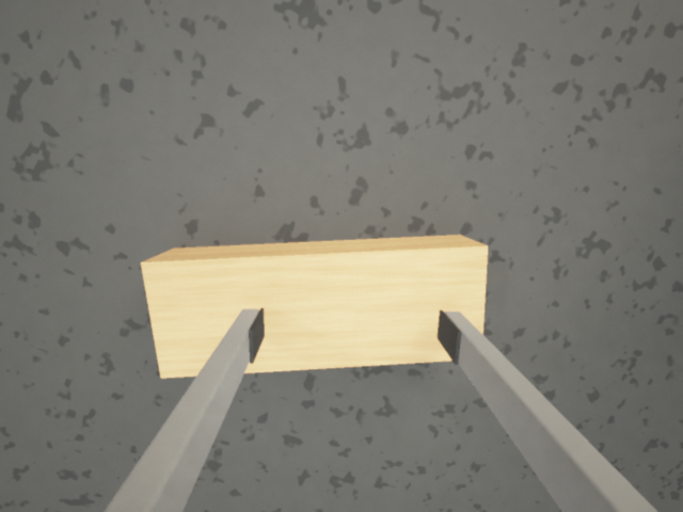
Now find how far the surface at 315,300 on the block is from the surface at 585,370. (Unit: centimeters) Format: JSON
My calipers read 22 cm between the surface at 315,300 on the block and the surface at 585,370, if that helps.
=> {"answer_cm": 22}
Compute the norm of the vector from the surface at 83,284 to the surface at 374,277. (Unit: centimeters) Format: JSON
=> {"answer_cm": 19.4}
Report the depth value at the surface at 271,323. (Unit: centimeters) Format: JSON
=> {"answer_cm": 19.5}
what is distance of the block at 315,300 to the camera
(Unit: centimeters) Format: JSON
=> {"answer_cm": 19.3}
